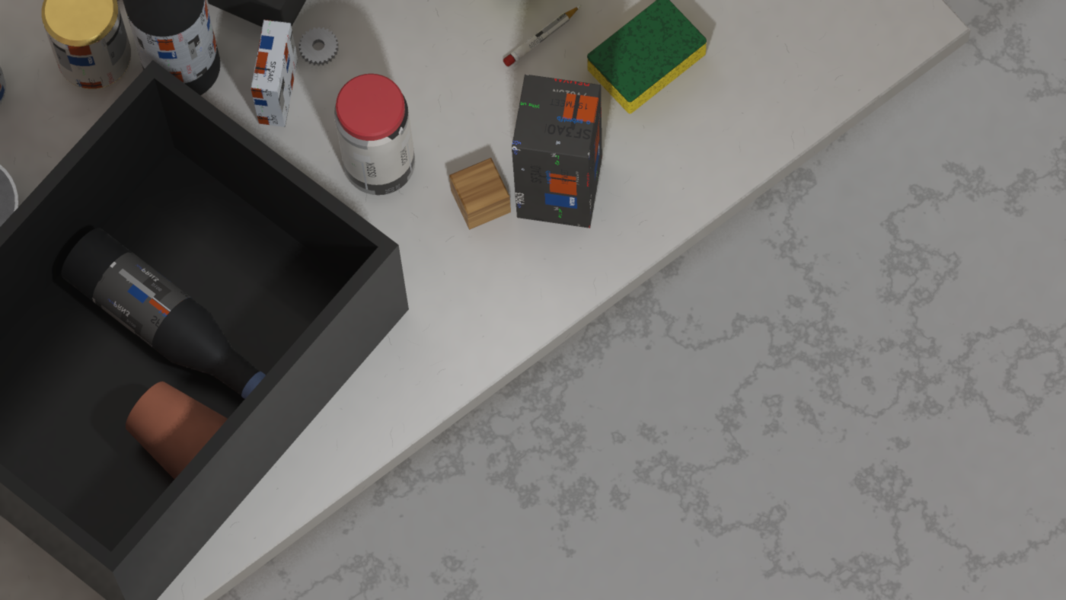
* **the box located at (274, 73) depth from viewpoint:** 360 centimeters
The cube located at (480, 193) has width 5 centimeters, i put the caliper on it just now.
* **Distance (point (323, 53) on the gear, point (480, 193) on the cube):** 24 centimeters
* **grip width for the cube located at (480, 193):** 5 centimeters
